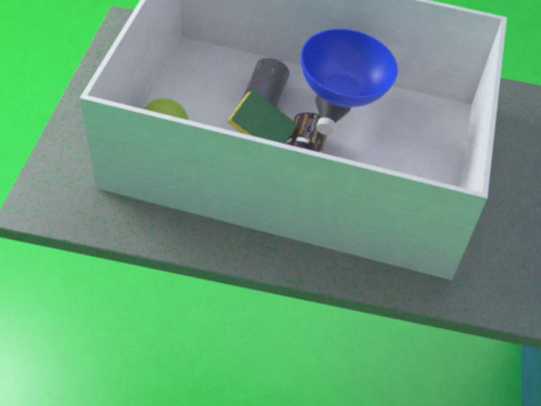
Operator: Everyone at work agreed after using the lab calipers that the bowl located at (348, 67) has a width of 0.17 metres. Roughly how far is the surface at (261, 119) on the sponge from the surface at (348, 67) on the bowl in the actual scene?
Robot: approximately 0.19 metres
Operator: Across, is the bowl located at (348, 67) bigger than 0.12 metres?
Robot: yes
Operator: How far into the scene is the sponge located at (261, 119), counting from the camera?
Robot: approximately 1.41 metres
